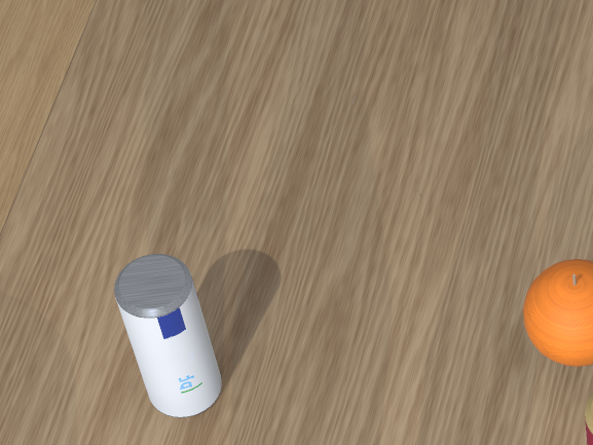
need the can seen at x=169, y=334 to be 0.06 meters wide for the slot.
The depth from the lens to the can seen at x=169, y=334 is 1.79 meters.
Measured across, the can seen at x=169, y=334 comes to 0.05 meters.
